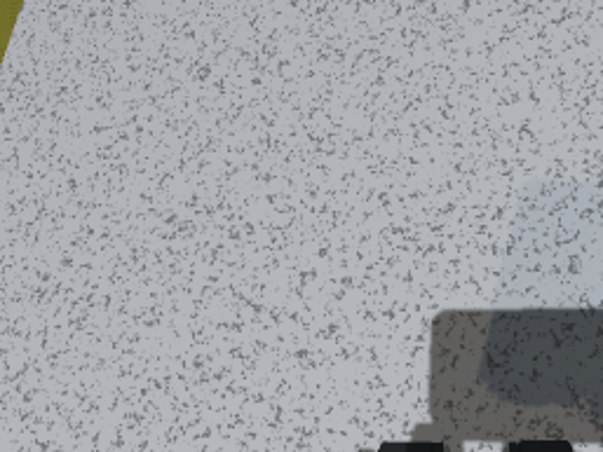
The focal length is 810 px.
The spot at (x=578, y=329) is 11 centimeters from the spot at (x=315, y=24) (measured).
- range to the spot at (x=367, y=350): 18 centimeters
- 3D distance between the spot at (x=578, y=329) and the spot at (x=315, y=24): 11 centimeters
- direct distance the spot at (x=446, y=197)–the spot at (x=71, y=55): 12 centimeters
